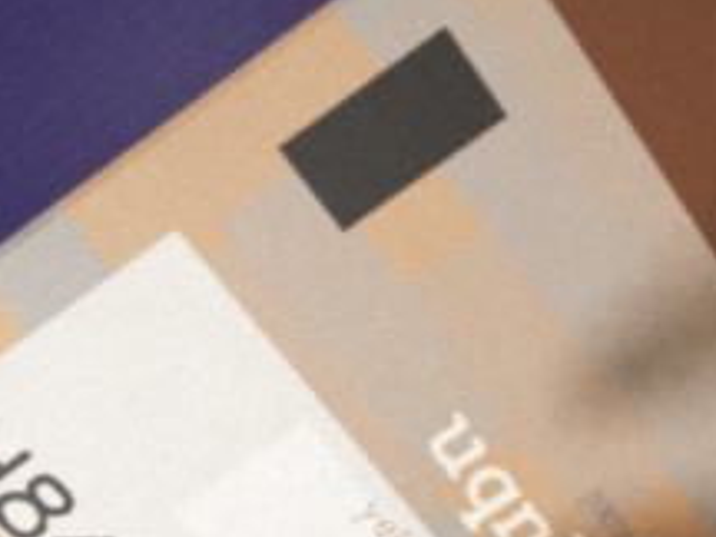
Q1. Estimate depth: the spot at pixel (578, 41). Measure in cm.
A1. Approx. 15.7 cm.

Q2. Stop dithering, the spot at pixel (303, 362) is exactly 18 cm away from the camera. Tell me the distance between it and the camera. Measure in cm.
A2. 18 cm.

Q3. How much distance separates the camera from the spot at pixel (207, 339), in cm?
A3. Approx. 18.1 cm.

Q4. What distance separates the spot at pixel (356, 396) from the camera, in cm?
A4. Approx. 18.1 cm.

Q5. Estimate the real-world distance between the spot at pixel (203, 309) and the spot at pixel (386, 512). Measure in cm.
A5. Approx. 5.3 cm.

